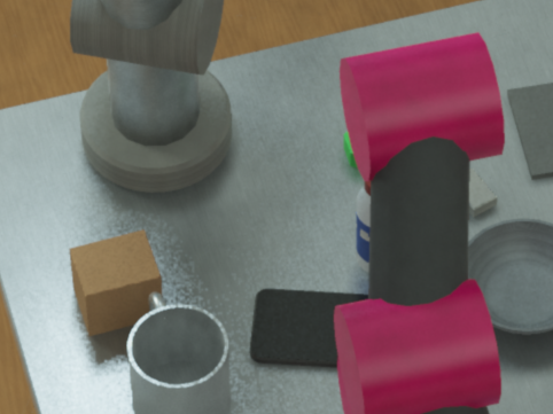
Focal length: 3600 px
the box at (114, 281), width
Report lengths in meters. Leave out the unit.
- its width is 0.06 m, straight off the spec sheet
0.06

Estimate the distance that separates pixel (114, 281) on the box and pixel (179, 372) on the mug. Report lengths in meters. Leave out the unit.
0.08

